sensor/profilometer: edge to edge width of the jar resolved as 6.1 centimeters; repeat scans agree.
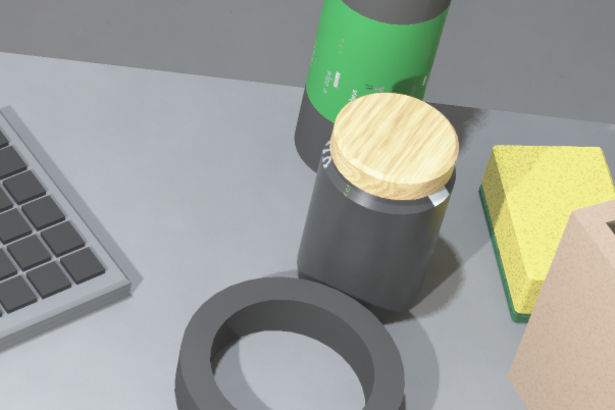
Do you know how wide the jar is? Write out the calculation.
Physical size = 6.1 cm (from the question)
No estimate is needed, so the answer is 6.1 cm.
